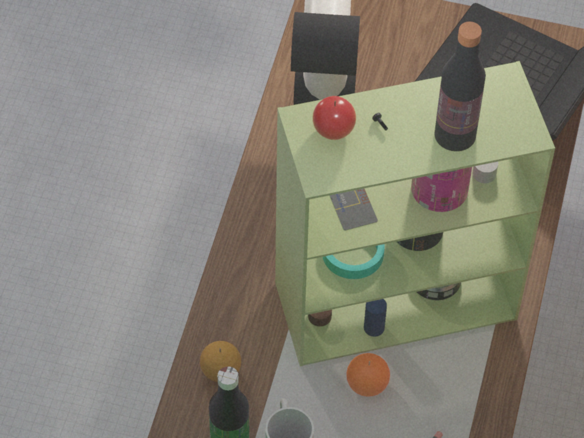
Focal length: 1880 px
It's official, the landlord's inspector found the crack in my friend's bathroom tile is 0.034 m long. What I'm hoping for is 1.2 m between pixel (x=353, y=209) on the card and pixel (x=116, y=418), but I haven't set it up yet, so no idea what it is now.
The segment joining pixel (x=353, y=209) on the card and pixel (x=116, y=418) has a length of 1.1 m.
